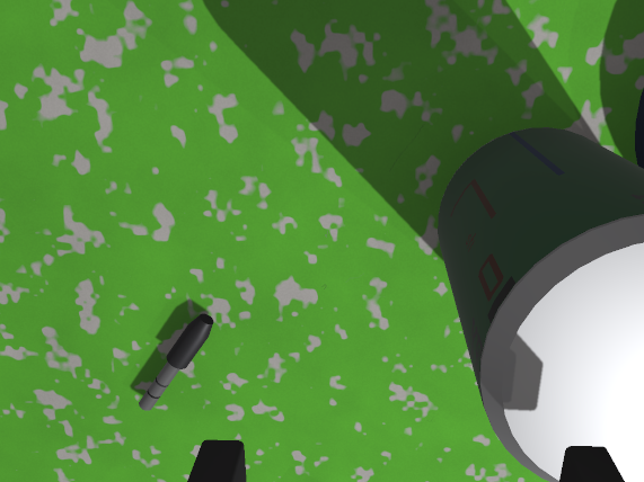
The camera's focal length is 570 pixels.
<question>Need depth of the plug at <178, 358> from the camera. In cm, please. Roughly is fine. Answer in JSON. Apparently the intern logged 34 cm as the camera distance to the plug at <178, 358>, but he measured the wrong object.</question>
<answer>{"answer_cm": 25}</answer>
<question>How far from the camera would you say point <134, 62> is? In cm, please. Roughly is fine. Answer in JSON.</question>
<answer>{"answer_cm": 21}</answer>
